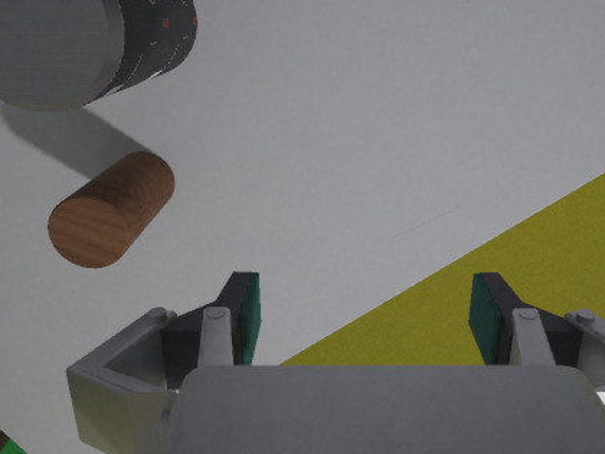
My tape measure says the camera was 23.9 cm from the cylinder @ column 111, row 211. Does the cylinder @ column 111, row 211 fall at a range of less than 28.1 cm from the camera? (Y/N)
Y
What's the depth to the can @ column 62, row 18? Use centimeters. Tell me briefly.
The depth is 17.3 cm.
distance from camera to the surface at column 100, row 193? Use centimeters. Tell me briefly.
24.2 cm.
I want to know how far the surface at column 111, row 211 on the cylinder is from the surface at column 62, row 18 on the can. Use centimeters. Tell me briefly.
Straight line: 9 cm.
